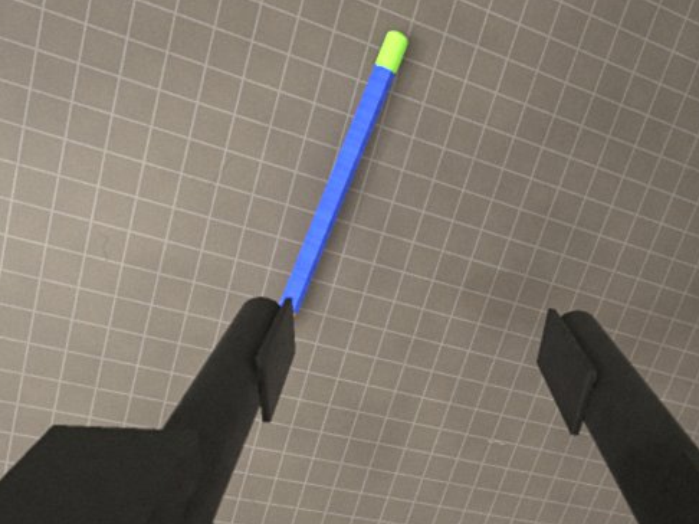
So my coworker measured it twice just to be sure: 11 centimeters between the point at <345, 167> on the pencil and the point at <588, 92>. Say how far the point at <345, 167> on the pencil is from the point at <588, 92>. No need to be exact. 11 centimeters.
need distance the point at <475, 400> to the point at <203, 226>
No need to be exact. About 15 centimeters.
